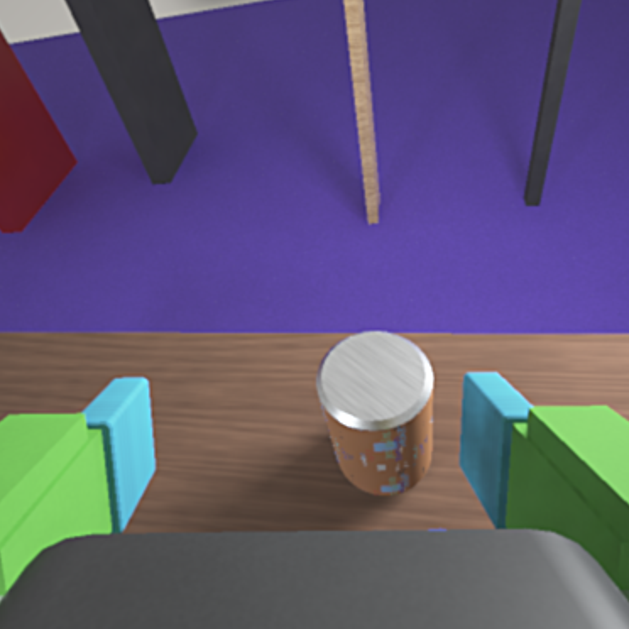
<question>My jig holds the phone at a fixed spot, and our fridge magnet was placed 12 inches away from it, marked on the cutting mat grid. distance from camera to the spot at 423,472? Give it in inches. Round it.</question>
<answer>15 inches</answer>
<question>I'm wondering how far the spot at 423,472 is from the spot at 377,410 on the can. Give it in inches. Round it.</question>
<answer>4 inches</answer>
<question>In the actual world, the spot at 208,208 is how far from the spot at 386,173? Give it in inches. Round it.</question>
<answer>31 inches</answer>
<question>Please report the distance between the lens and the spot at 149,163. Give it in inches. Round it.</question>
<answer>86 inches</answer>
